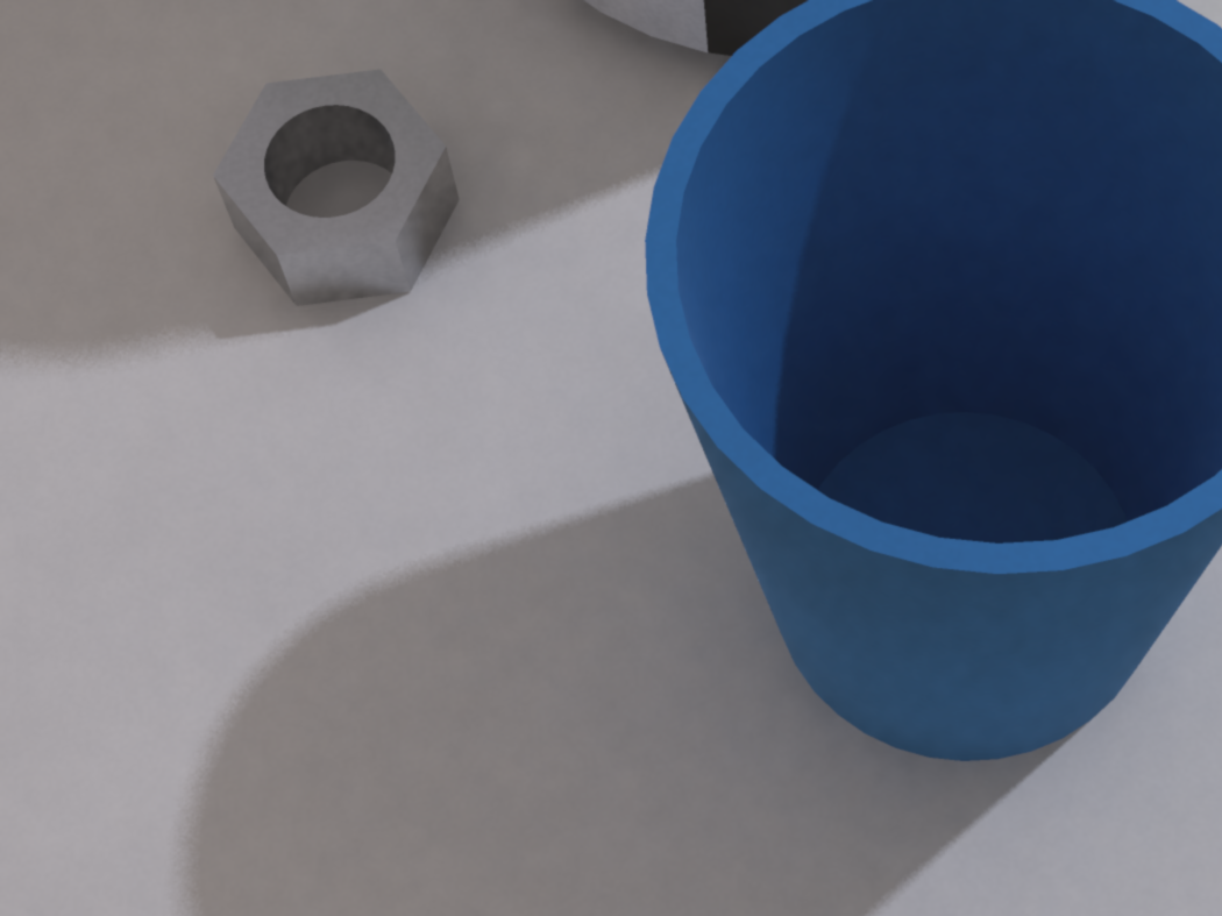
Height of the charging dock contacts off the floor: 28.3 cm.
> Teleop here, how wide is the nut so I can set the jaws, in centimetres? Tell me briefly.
2.9 cm, roughly.
